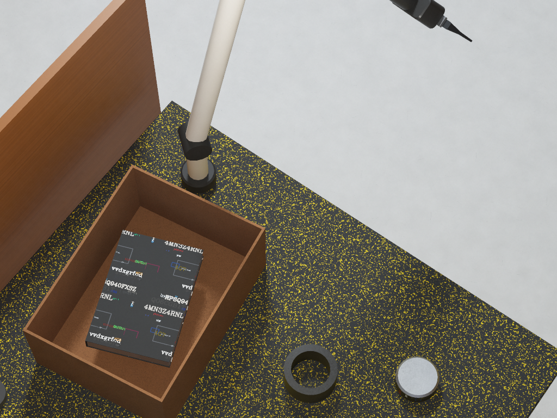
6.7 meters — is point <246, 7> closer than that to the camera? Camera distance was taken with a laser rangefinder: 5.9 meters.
yes
